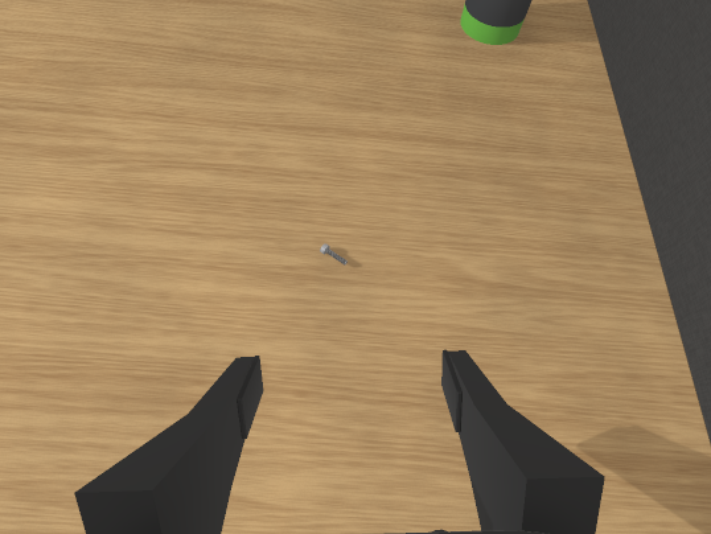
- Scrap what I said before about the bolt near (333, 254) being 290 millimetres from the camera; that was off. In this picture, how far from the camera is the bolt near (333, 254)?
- approximately 261 millimetres
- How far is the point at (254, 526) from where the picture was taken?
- approximately 201 millimetres
